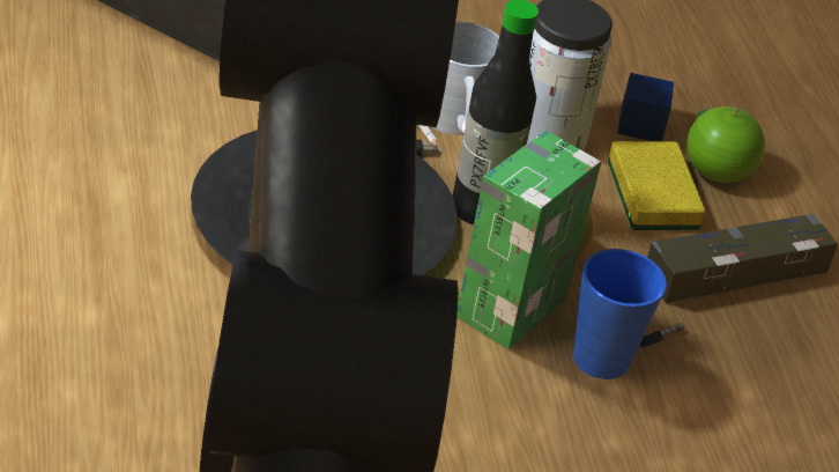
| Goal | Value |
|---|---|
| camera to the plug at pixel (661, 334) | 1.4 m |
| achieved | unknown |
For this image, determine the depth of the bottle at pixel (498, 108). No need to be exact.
1.6 m
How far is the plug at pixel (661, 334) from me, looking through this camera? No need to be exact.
1.6 m
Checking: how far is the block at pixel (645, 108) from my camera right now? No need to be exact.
1.8 m
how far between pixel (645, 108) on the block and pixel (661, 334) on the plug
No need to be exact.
0.3 m
